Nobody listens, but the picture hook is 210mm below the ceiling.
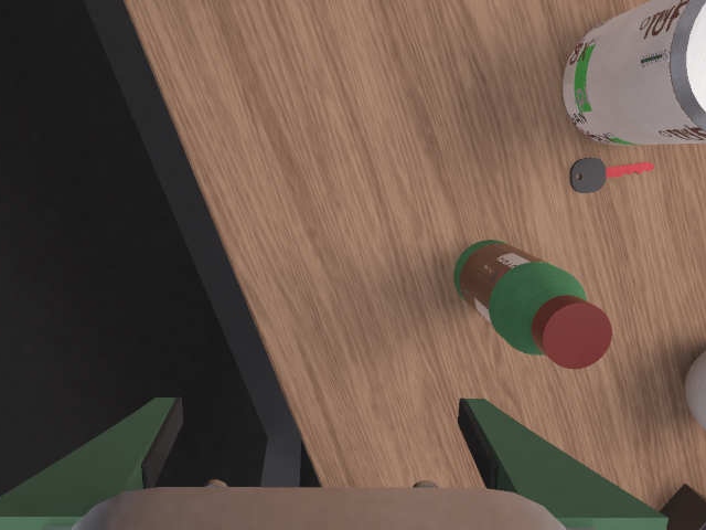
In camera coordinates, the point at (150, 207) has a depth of 959mm.
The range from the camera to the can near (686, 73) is 233mm.
